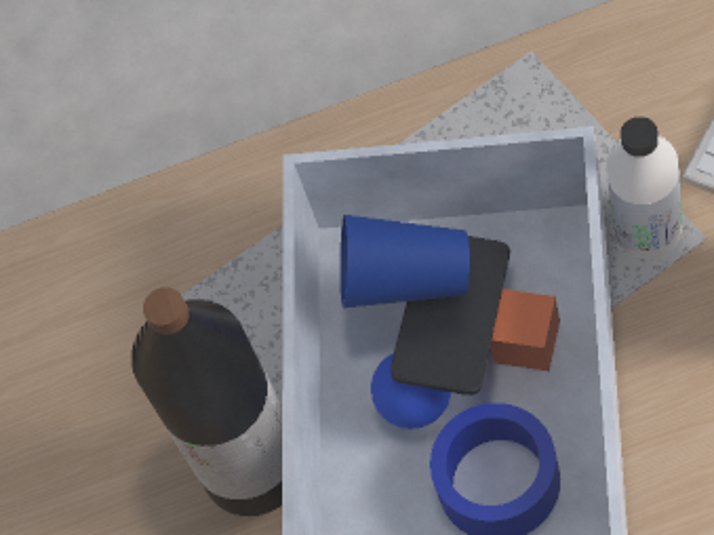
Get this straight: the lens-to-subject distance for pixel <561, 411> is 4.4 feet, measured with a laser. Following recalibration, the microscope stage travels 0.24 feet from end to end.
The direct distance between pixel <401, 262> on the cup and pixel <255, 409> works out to 0.4 feet.
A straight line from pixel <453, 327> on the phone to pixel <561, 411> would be 0.3 feet long.
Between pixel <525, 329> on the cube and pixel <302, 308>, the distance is 0.4 feet.
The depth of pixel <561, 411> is 4.4 feet.
